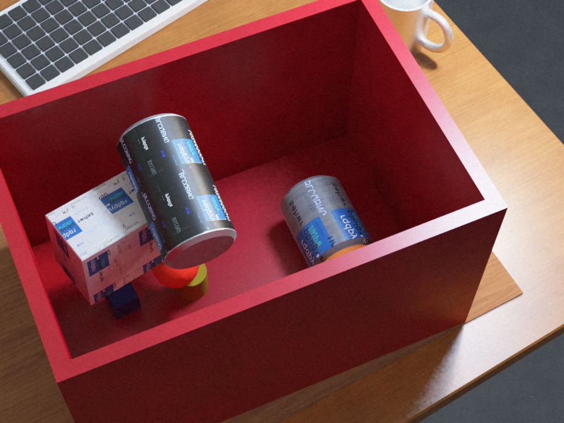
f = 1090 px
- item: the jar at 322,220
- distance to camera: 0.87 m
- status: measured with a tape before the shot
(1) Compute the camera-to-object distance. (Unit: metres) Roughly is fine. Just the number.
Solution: 0.87
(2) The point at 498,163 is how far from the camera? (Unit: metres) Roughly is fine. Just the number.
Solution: 0.97
